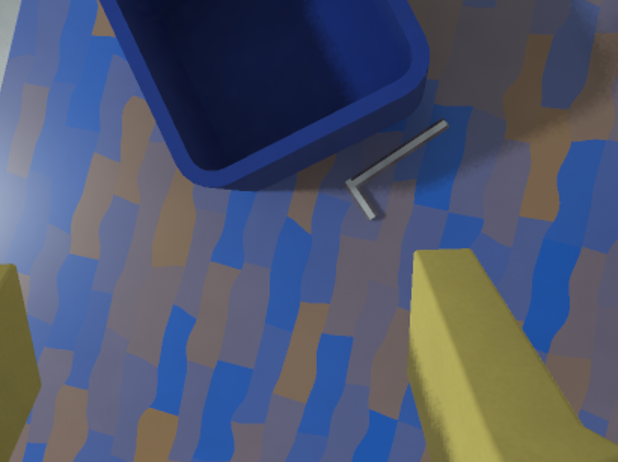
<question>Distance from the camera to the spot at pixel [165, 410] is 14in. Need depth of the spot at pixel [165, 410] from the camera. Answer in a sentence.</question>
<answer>That's given as 14in.</answer>
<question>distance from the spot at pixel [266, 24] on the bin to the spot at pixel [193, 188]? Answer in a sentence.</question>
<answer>I get 3.5in.</answer>
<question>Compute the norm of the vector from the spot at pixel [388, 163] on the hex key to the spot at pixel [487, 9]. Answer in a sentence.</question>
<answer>I get 3.4in.</answer>
